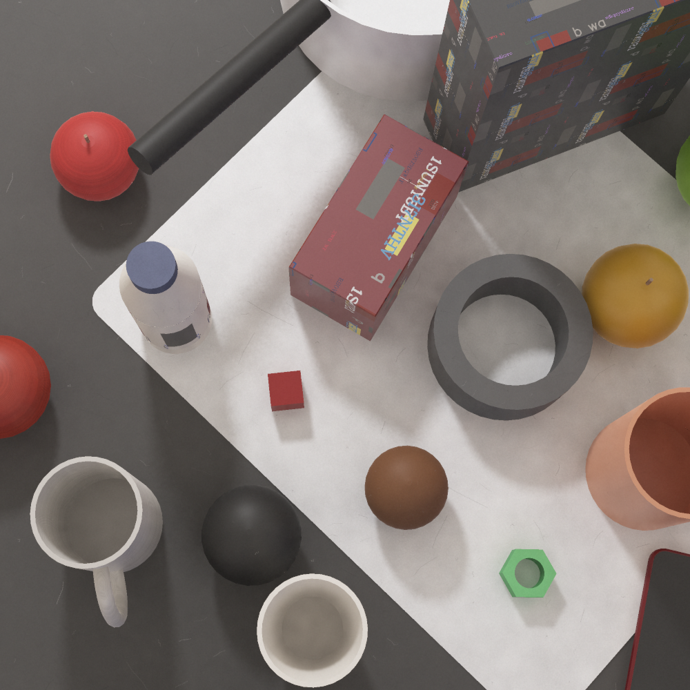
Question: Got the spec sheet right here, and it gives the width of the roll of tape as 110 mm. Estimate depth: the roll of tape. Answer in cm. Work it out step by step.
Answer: Actual size = 11.0 cm, as given
Edges: (436, 306), (584, 369)
Apparent size = sqrt((584 - 436)^2 + (369 - 306)^2) = 161 px
Focal length ≈ 1230 px
Depth = focal length * actual size / apparent size = 1230 * 11.0 / 161 = 84.0 cm
